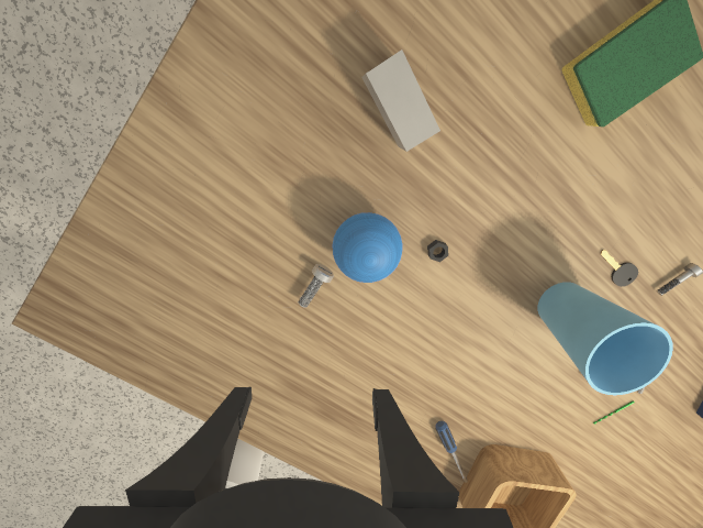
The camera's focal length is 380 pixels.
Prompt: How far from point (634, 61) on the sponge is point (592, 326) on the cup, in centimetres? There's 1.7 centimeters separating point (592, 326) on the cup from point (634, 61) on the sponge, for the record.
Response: 1.7 centimeters can't be right. It looks like about 23 centimeters.

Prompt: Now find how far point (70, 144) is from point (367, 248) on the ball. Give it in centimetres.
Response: ~97.4 centimeters

